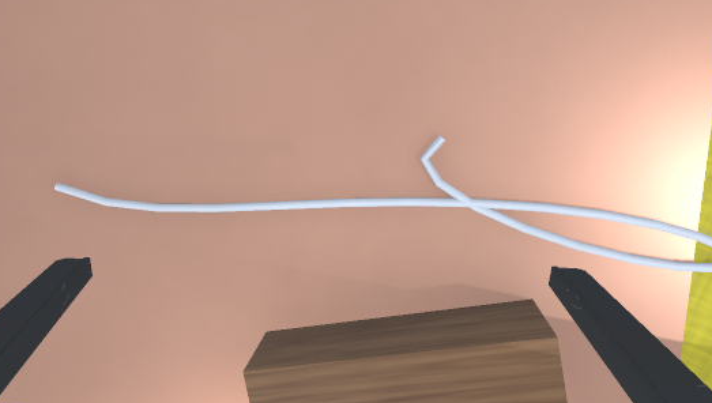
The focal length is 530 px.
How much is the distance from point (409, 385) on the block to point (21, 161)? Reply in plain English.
Taking depth into account, point (409, 385) on the block and point (21, 161) are 179 mm apart.
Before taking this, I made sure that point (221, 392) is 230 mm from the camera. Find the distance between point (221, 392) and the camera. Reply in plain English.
Relative to the camera, point (221, 392) sits at a depth of 230 mm.
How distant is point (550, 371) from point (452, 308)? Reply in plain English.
Going straight from point (452, 308) to point (550, 371) covers 44 mm.
